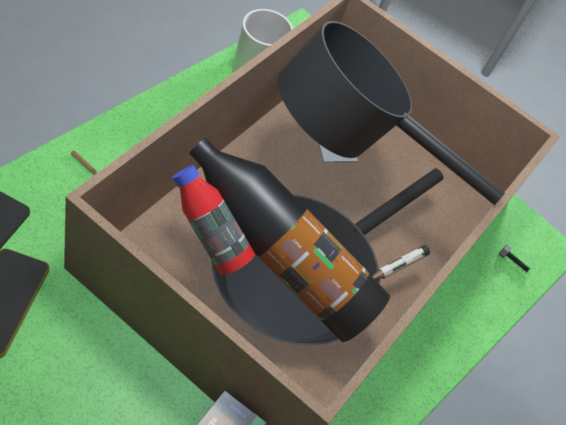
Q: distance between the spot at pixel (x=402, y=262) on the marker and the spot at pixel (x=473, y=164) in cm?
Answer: 28.1 centimeters.
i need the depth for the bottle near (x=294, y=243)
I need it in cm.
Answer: 100.1 centimeters.
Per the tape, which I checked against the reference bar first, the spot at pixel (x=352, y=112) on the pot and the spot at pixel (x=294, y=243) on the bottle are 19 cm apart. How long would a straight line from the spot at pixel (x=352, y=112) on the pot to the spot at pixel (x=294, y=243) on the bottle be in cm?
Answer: 19 centimeters.
